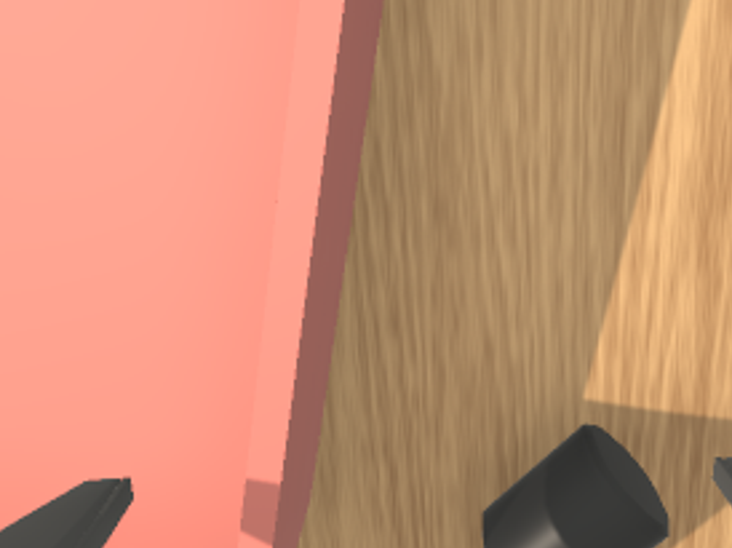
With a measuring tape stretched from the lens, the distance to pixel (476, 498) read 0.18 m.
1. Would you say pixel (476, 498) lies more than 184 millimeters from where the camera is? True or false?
false
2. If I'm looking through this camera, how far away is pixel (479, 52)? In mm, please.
140 millimeters from the camera.
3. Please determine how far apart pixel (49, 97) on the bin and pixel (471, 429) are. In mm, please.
It comes to 128 millimeters.
